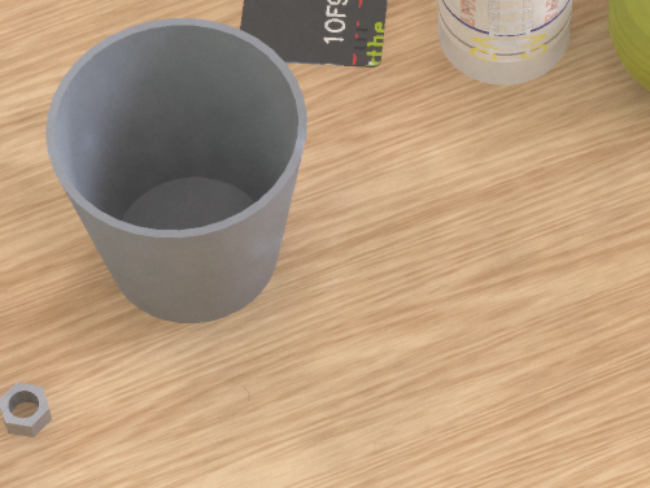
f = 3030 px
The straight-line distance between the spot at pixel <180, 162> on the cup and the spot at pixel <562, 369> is 15.8 cm.
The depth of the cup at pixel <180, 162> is 109.7 cm.
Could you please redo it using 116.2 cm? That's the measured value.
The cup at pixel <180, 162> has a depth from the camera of 116.2 cm.
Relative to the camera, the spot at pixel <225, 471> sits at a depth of 110.8 cm.
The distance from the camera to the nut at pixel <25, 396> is 112.1 cm.
